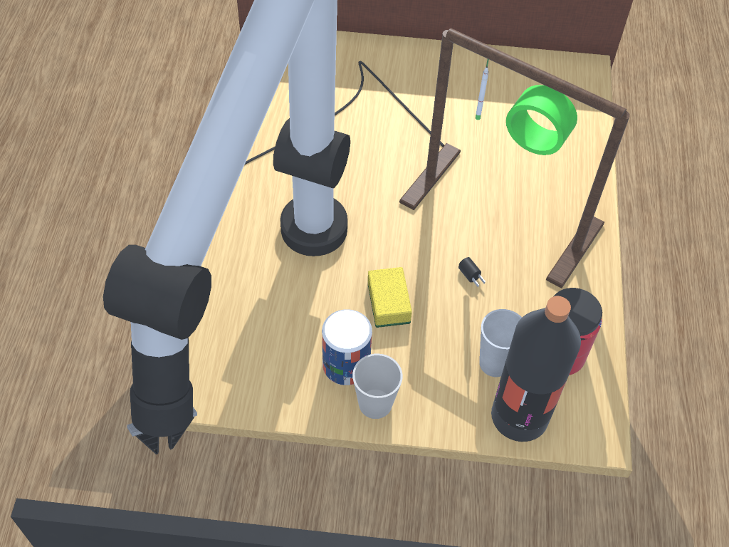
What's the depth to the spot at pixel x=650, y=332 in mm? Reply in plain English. That's 2486 millimeters.
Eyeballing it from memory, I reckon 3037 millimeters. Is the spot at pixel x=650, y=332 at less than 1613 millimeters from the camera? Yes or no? no
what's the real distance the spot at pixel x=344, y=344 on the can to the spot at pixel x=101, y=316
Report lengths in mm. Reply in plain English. It's about 1216 millimeters.
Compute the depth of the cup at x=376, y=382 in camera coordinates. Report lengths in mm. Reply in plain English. 1497 millimeters, roughly.
